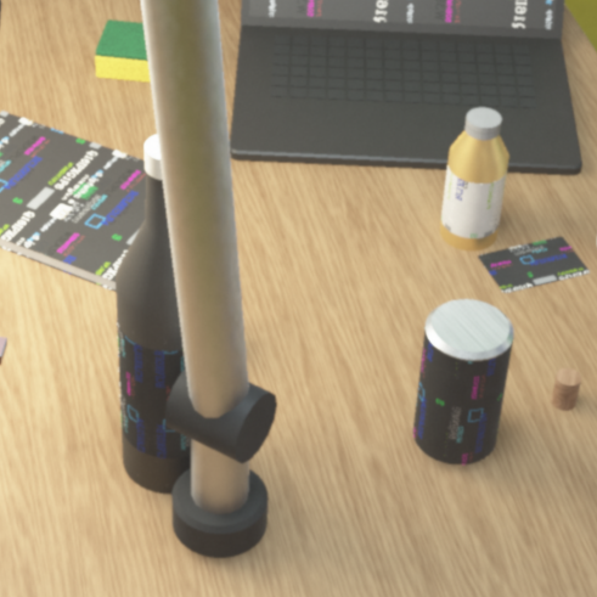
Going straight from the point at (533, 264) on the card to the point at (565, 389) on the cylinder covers 18.2 centimetres.
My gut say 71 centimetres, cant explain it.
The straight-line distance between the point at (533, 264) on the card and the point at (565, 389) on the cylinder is 18.2 centimetres.
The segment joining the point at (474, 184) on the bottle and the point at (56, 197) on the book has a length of 38 centimetres.
